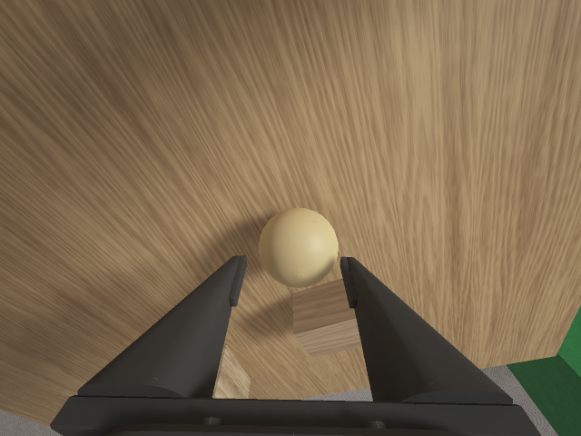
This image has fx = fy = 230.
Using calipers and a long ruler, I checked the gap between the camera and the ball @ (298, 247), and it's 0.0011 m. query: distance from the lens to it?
It looks closer to 0.1 m, so I'd double-check that 0.0011 m.

